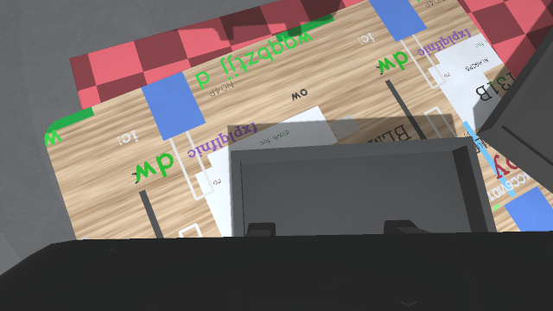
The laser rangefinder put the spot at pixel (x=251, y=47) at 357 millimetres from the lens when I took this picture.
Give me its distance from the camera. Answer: That's given as 357 millimetres.
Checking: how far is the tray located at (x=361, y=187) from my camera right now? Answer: That's 317 millimetres.
